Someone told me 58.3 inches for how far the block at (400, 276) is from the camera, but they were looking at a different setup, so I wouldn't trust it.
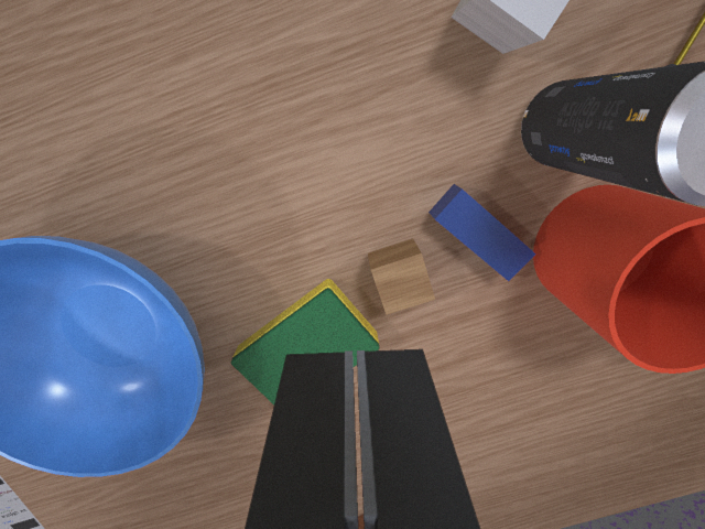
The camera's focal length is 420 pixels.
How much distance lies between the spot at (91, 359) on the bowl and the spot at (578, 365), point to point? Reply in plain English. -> Straight line: 15.1 inches.
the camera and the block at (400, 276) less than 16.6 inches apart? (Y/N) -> Y
